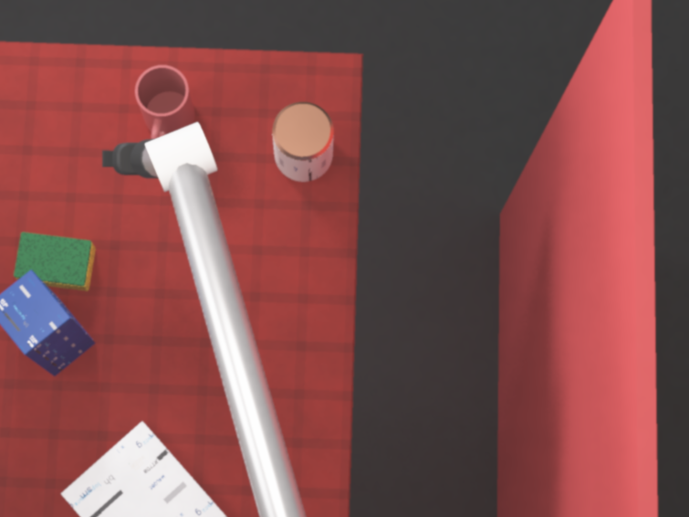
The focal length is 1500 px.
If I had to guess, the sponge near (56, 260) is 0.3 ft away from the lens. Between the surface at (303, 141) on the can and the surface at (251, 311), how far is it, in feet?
0.8 ft
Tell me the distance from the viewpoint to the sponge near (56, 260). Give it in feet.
6 ft
